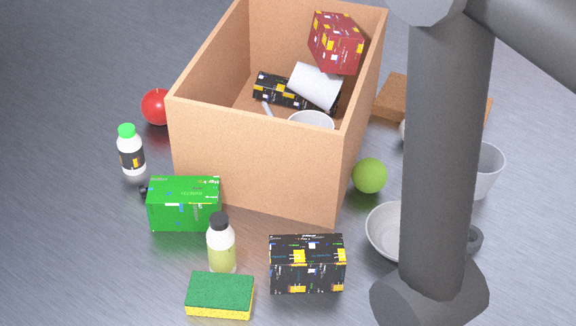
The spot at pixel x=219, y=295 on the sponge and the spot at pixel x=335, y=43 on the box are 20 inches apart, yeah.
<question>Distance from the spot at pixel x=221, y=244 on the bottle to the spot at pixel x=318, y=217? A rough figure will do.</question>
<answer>8 inches</answer>
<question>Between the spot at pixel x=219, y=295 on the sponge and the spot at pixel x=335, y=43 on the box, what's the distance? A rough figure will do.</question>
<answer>20 inches</answer>
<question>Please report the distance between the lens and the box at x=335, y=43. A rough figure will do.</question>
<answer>46 inches</answer>
